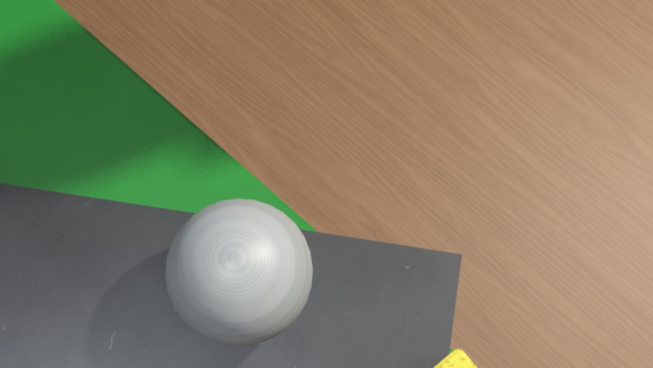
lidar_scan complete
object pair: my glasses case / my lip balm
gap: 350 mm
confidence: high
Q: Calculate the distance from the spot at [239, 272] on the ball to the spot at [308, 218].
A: Roughly 743 mm
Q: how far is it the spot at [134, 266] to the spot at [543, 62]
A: Roughly 808 mm
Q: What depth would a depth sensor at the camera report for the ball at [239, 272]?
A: Roughly 515 mm
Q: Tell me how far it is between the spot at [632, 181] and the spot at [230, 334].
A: Roughly 829 mm
